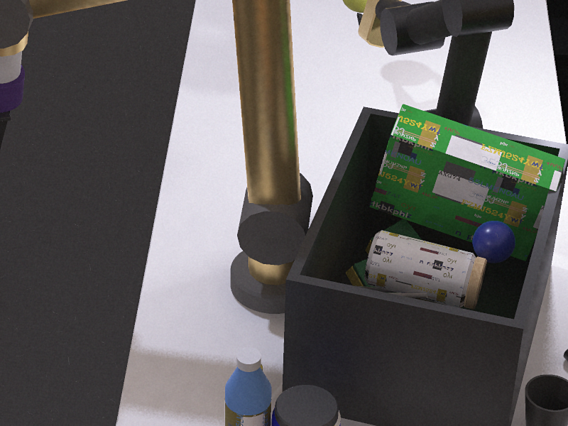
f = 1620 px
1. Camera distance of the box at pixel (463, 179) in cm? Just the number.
222
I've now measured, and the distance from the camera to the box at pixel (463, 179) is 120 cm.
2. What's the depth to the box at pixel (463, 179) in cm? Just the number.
120
